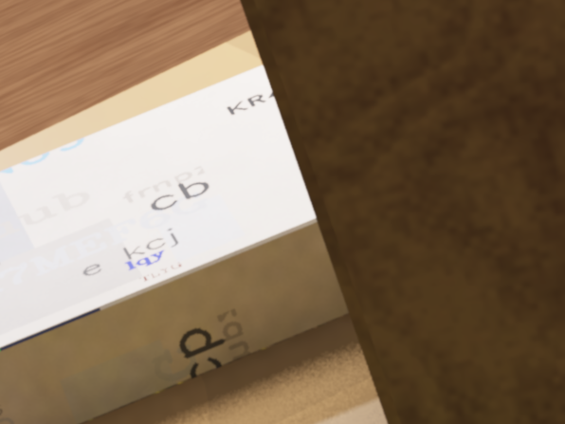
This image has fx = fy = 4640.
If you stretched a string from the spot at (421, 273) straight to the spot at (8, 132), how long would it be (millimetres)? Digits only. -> 2530
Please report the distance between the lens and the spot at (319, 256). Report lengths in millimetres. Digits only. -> 1179
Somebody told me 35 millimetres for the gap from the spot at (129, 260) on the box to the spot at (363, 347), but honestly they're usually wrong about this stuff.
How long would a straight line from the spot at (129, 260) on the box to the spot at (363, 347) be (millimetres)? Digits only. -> 322
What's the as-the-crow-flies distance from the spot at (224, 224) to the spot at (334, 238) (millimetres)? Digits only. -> 330
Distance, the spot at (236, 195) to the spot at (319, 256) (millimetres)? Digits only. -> 34
